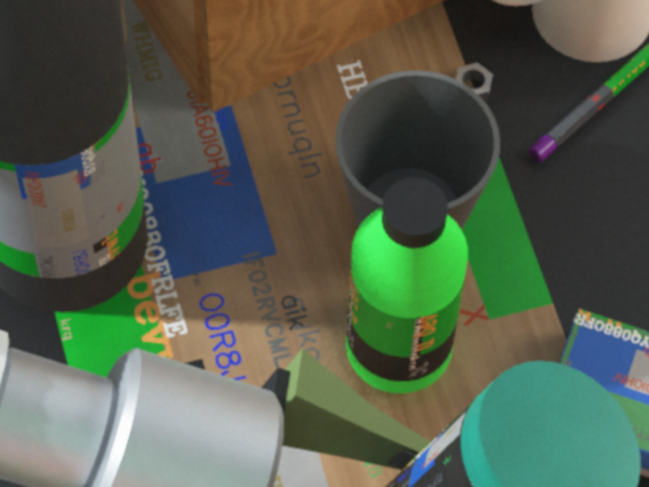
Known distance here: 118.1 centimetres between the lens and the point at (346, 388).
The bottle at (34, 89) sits 127.7 centimetres from the camera.
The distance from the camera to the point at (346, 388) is 118.1 centimetres.
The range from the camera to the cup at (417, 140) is 157.6 centimetres.
